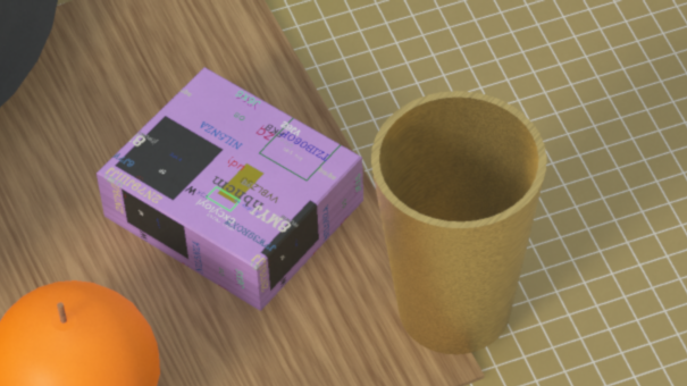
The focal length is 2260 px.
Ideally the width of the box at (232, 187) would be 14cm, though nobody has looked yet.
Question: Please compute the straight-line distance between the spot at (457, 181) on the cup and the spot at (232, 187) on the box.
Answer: A string stretched from the spot at (457, 181) on the cup to the spot at (232, 187) on the box would measure 9.5cm.

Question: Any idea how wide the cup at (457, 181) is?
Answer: The cup at (457, 181) measures 6cm across.

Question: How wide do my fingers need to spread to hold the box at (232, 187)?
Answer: The box at (232, 187) measures 8.9cm across.

